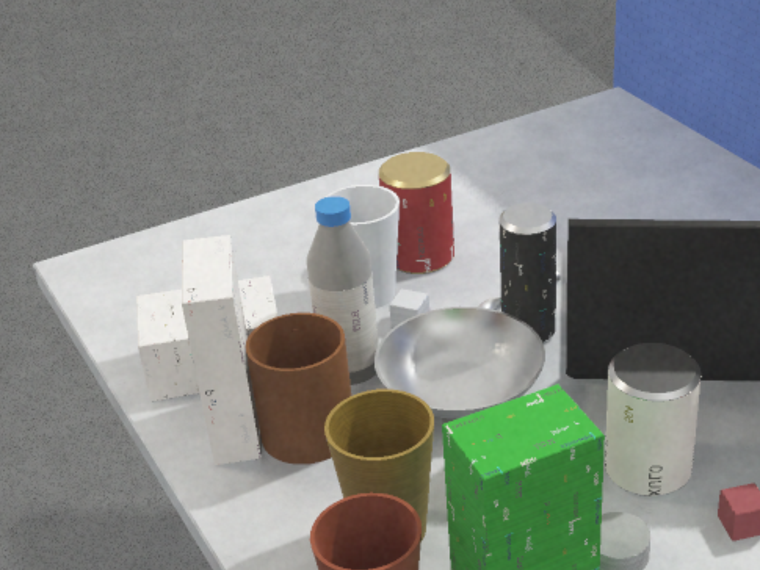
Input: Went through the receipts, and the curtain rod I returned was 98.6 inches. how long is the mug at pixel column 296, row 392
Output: 5.1 inches
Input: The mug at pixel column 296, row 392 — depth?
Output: 39.7 inches
